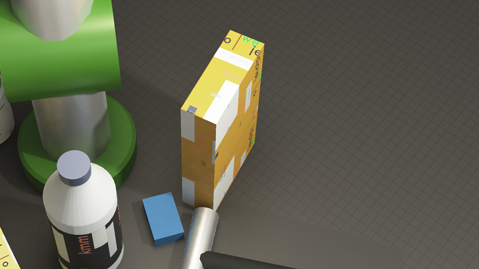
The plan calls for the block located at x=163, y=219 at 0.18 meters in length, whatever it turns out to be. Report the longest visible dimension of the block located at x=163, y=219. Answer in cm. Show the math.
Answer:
Depth: about 102.0 cm
Endpoints: (156, 196), (170, 242)
Size in the image = sqrt((170 - 156)^2 + (242 - 196)^2) = 48 px
Focal length: about 970 px
True size = depth * size in the image / focal length = 102.0 * 48 / 970 = 5.0 cm
